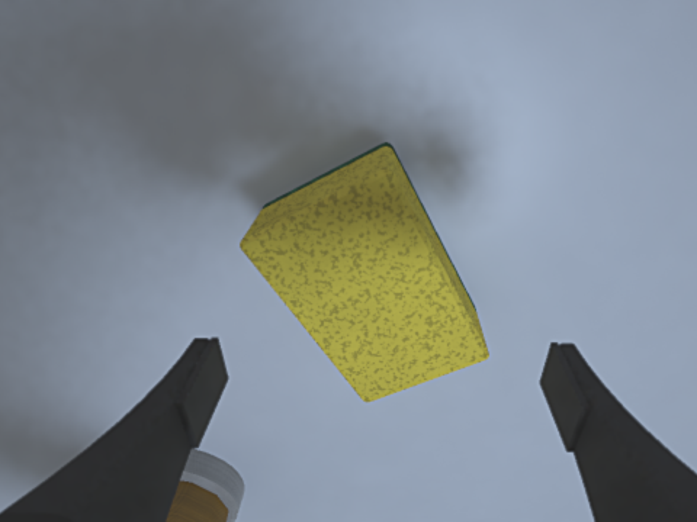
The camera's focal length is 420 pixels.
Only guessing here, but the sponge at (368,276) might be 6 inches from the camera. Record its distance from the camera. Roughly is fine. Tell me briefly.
It's about 7 inches away.
